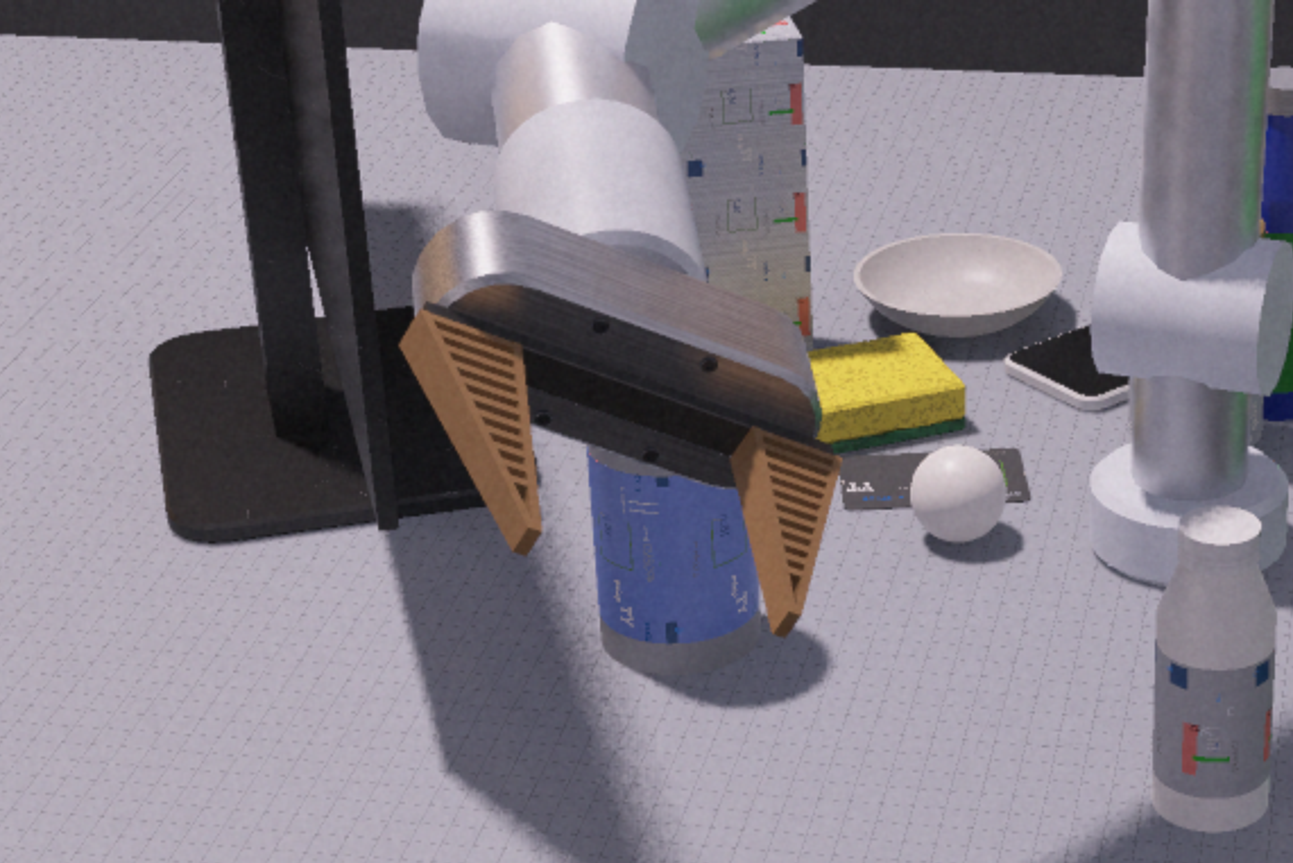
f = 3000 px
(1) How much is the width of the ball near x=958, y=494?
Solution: Measured across, the ball near x=958, y=494 comes to 4.1 cm.
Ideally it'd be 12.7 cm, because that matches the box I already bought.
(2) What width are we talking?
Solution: The width across the ball near x=958, y=494 works out to 4.1 cm.
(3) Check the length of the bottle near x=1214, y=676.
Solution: The longest visible dimension of the bottle near x=1214, y=676 is 12.5 cm.
